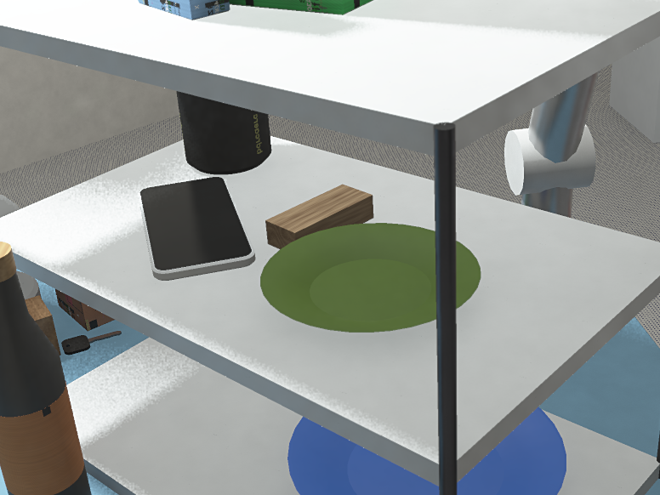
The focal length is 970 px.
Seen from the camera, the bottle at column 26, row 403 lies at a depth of 67 centimetres.
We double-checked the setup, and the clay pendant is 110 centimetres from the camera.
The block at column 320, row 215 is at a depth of 70 centimetres.
